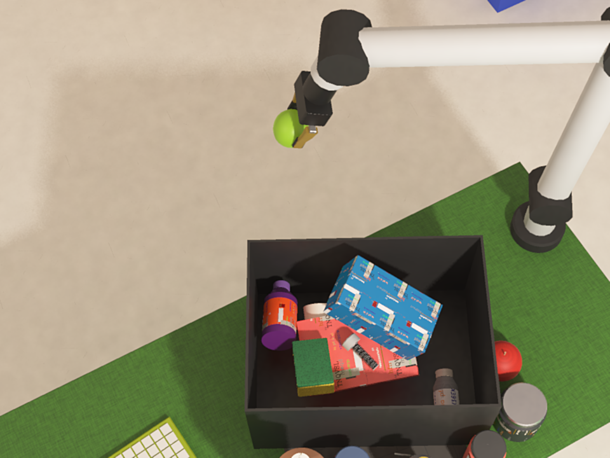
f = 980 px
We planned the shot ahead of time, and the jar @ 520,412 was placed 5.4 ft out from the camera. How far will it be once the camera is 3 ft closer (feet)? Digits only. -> 2.4
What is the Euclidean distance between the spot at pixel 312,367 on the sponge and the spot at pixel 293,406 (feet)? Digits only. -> 0.5
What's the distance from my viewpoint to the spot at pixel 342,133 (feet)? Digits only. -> 9.2
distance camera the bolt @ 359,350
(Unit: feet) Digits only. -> 5.5
